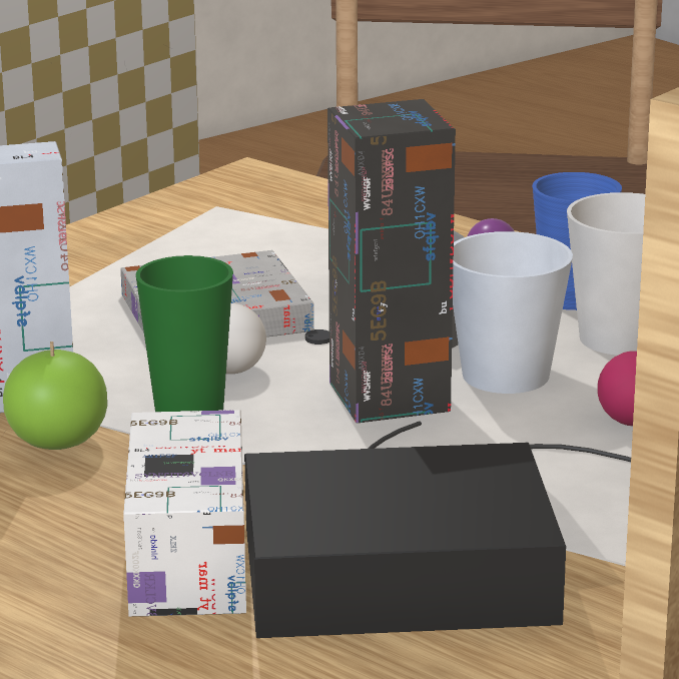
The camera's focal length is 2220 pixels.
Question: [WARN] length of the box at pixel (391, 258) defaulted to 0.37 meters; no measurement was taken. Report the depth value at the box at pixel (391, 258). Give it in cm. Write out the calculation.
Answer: Actual span ~ 22.1 cm
Endpoints: (391, 102), (391, 418)
Span in pixels = 418 - 102 = 316 px
Depth = focal length * actual span / span in pixels = 2220 * 22.1 / 316 = 155.3 cm
